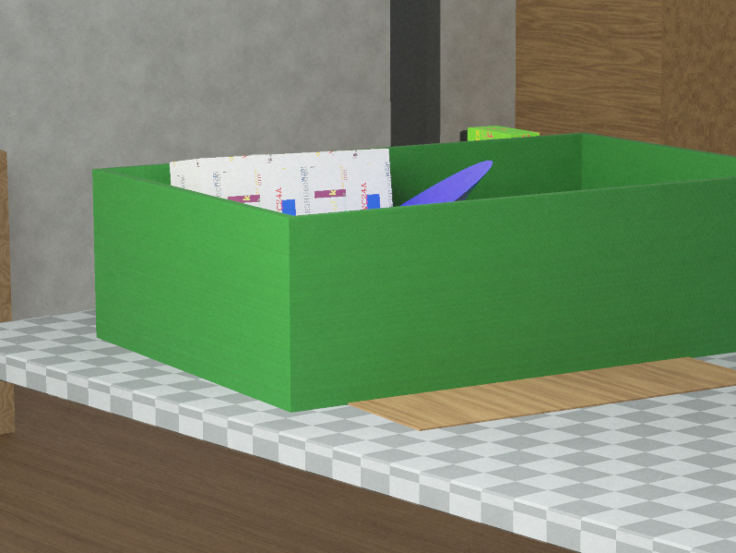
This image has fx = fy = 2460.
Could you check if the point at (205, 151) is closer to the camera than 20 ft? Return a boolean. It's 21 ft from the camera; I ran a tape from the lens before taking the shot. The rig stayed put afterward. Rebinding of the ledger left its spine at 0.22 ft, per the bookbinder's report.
false

